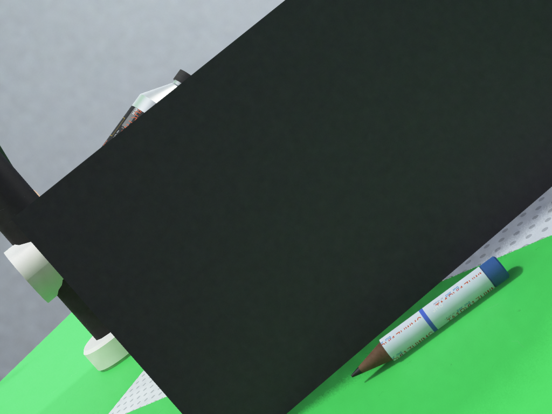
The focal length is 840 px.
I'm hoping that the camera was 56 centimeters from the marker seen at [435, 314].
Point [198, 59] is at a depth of 342 centimeters.
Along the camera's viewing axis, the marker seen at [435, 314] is 52 centimeters out.
